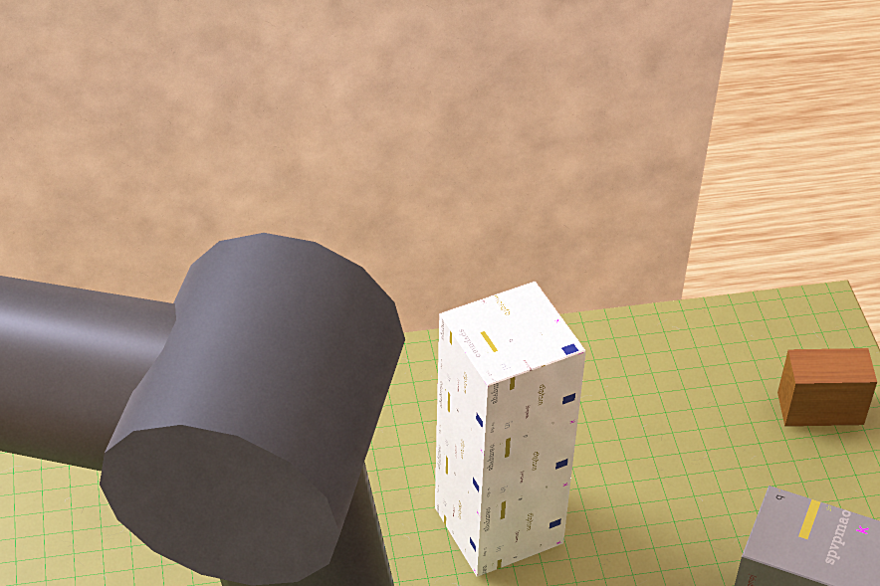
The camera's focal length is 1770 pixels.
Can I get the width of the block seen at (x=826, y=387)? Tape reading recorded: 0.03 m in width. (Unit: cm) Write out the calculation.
True size ≈ 3.0 cm (from the question)
There's nothing to calculate: the width is 3.0 cm.
